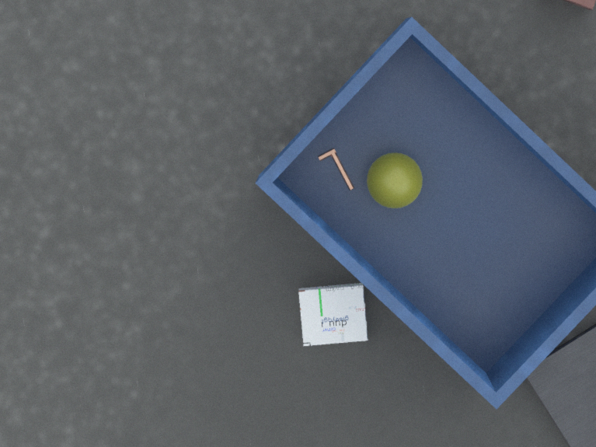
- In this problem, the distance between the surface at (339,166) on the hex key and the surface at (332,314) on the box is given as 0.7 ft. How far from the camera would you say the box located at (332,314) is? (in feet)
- The depth is 11.6 ft.
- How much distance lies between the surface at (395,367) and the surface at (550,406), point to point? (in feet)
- It comes to 0.8 ft.
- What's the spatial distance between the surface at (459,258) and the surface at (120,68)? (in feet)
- 1.8 ft
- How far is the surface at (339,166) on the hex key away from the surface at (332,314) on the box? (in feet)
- The stated value is 0.7 ft.
